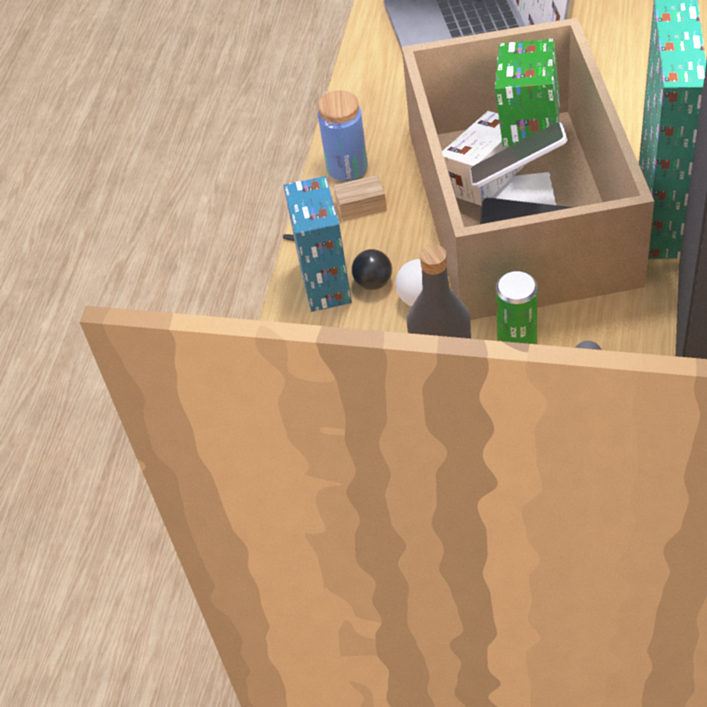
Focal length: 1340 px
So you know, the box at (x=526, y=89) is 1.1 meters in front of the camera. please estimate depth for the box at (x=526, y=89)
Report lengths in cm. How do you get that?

Depth ~ 110.0 cm (as stated)
No estimate is needed, so the answer is 110.0 cm.
